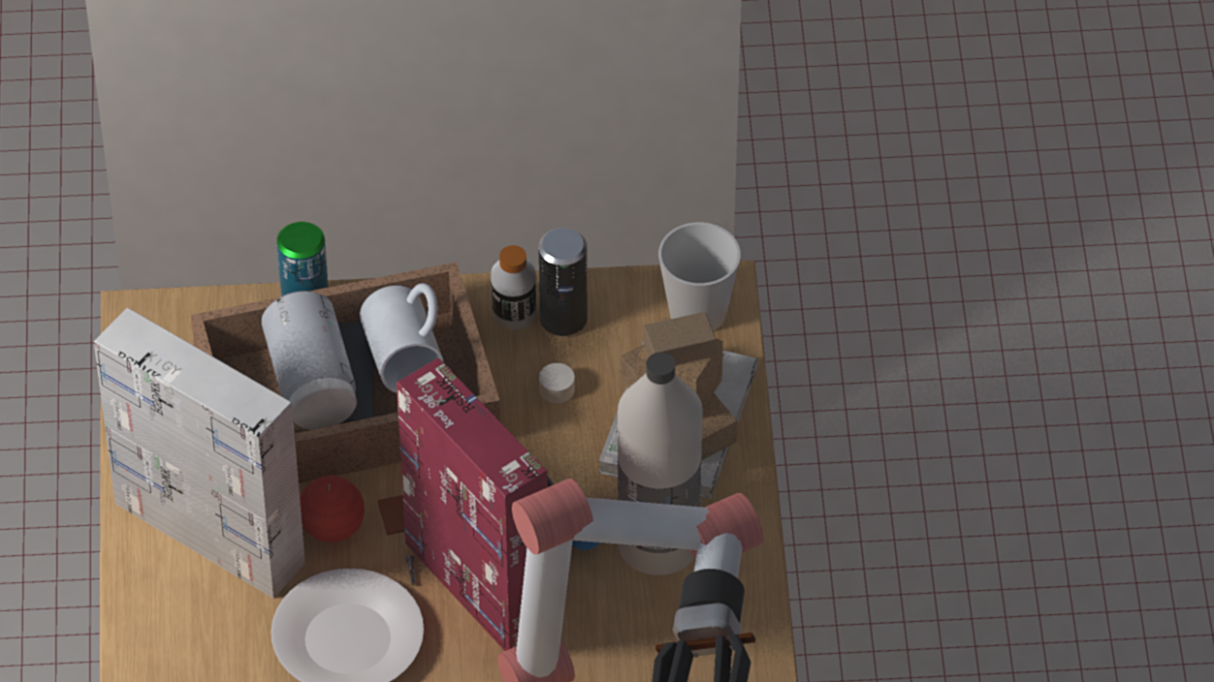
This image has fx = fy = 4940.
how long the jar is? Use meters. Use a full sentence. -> Along its longest axis, the jar measures 0.15 meters.
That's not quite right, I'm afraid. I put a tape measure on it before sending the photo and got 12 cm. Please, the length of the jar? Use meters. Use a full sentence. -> The longest visible dimension of the jar is 0.12 meters.
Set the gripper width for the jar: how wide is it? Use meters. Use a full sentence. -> The physical width of the jar comes out to 0.06 meters.
